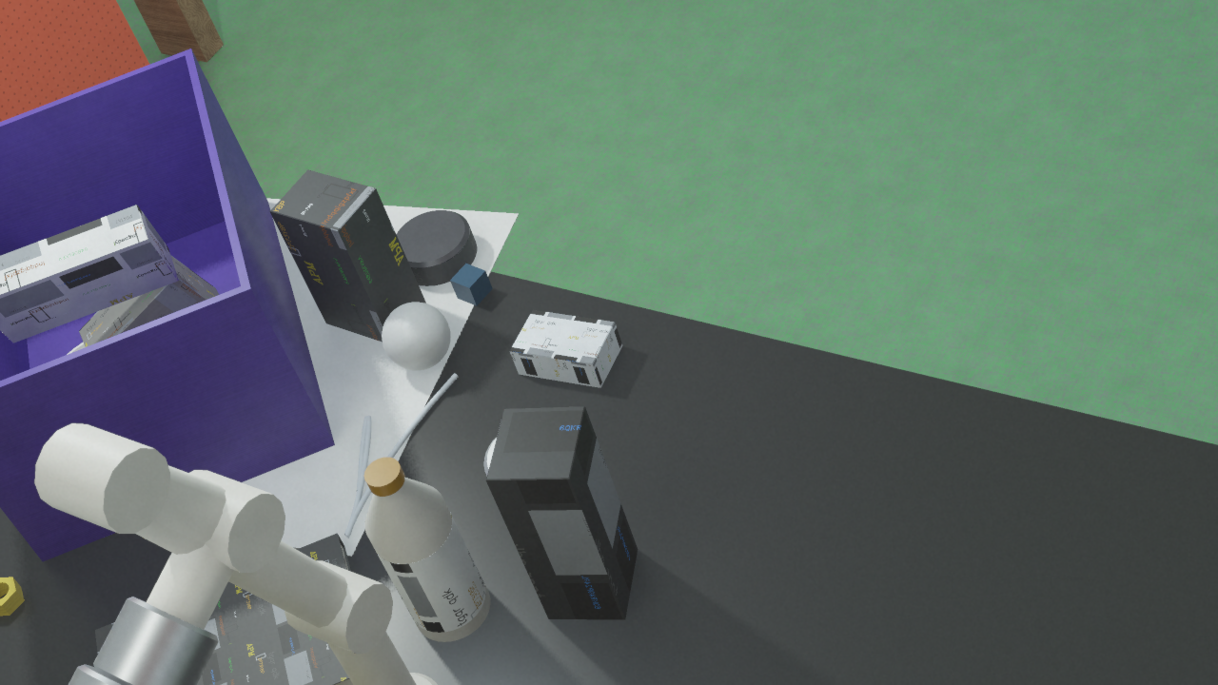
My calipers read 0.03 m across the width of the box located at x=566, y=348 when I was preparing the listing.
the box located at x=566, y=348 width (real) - 0.03 m
